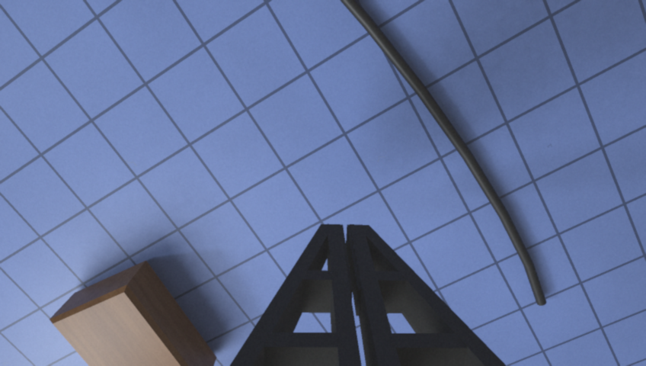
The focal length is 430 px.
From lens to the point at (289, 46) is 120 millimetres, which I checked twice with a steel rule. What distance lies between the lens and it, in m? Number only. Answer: 0.12
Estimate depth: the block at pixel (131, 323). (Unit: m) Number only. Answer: 0.135
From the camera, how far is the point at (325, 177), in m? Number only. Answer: 0.134
